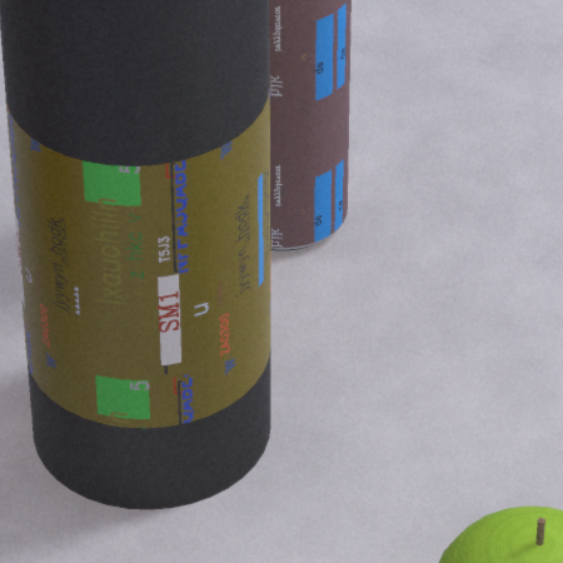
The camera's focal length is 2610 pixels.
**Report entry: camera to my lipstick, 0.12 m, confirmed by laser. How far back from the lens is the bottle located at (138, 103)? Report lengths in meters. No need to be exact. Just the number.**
0.82

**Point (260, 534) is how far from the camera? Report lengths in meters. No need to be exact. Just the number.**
0.93

